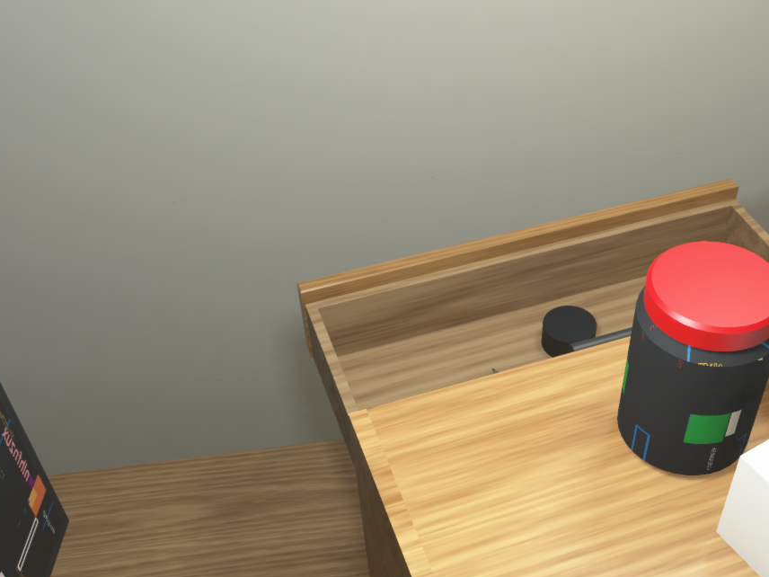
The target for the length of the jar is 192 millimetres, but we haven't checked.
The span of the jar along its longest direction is 116 millimetres.
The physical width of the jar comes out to 66 millimetres.
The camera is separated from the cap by 788 millimetres.
